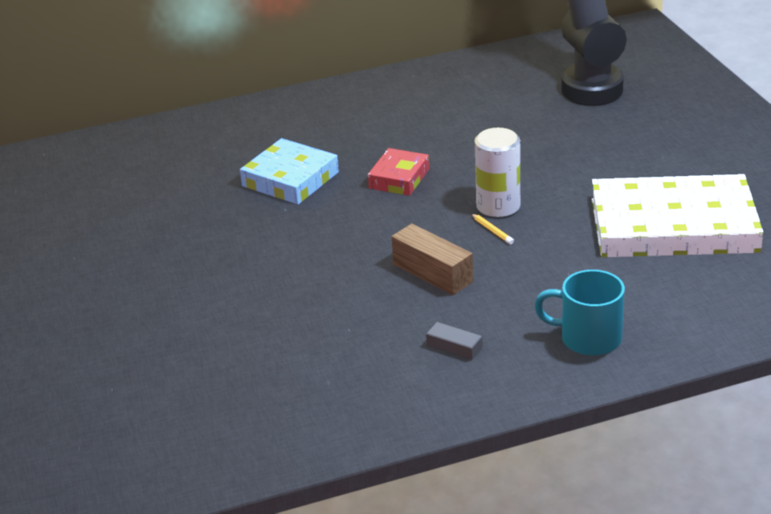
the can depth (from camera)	214 cm
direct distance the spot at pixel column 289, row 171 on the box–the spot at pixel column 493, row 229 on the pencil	34 cm
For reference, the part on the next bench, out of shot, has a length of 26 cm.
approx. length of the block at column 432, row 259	13 cm
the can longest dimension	13 cm
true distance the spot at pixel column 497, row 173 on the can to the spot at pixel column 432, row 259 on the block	19 cm
